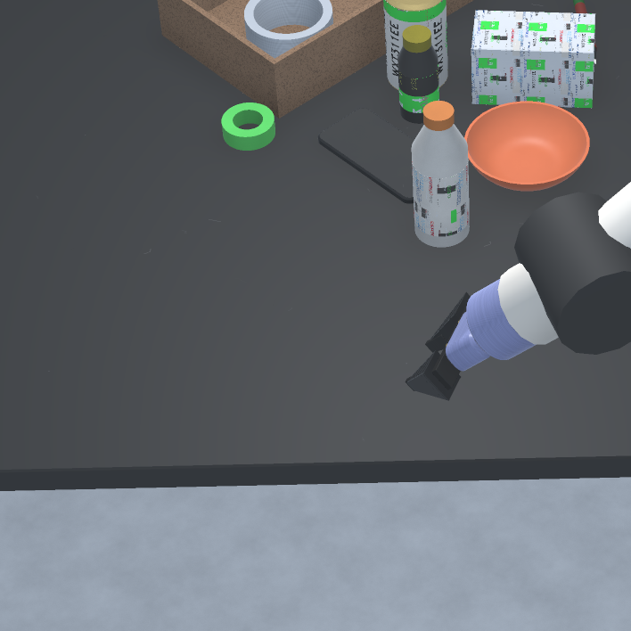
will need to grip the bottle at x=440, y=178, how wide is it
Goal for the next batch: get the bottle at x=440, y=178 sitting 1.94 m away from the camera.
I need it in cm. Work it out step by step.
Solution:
Distance from the camera ≈ 228.6 cm
Edge pixels: (413, 174), (468, 173)
Apparent span = √((468 − 413)² + (174 − 173)²) = 55 px
Focal length ≈ 2330 px
Physical span = distance from the camera × apparent span / focal length = 228.6 × 55 / 2330 = 5.4 cm
